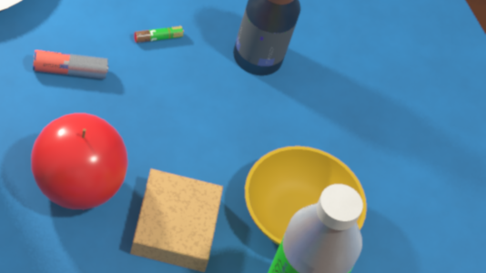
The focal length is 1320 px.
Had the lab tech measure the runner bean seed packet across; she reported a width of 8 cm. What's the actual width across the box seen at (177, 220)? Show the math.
Distance from the camera ≈ 107.0 cm
Endpoints: (140, 211), (213, 229)
Apparent size = √((213 − 140)² + (229 − 211)²) = 75 px
Actual size = distance from the camera × apparent size / focal length = 107.0 × 75 / 1320 = 6.1 cm
